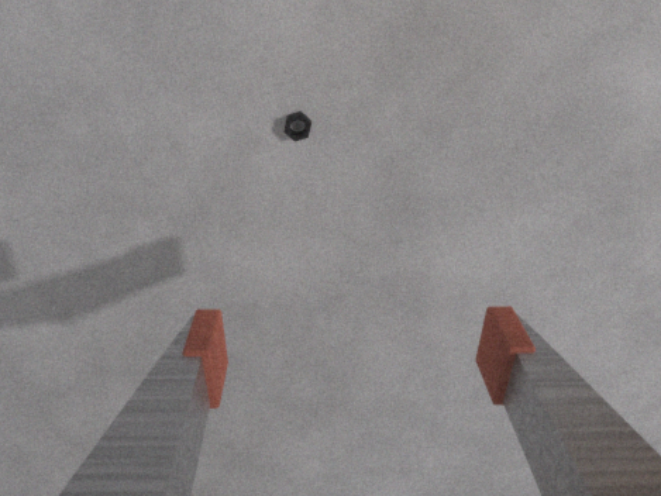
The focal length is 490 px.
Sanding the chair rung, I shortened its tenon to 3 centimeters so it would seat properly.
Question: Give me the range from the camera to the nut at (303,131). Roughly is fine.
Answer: 19 centimeters

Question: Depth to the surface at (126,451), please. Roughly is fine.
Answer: 9 centimeters

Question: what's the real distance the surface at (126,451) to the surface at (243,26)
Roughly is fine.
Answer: 15 centimeters

